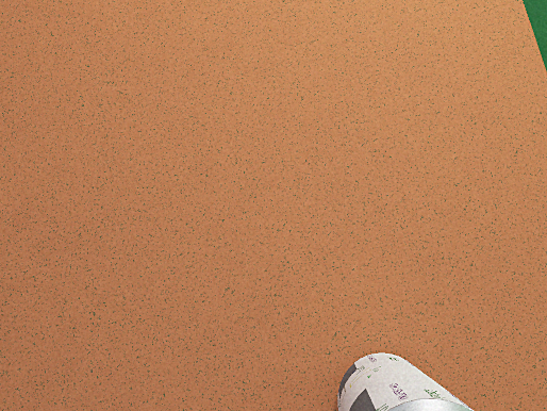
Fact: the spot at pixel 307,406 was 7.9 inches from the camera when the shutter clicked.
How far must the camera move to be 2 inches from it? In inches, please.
5.9 inches
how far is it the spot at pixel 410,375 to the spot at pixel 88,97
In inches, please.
~8.3 inches
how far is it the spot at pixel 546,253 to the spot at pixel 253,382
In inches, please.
~5.8 inches
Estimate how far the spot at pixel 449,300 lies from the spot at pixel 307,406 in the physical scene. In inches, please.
~3.2 inches
